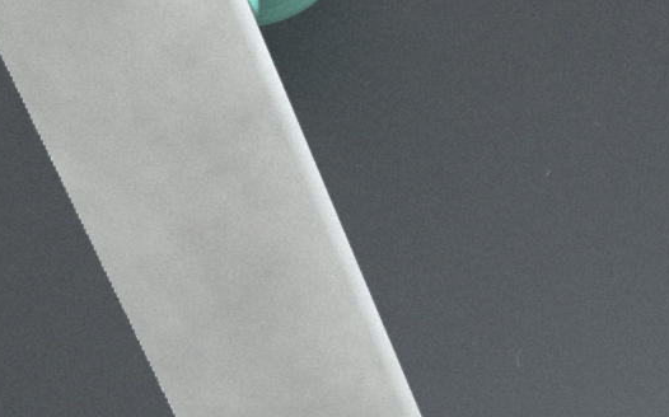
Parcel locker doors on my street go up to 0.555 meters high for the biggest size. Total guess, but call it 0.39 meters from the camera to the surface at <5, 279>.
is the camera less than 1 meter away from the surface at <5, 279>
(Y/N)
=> N
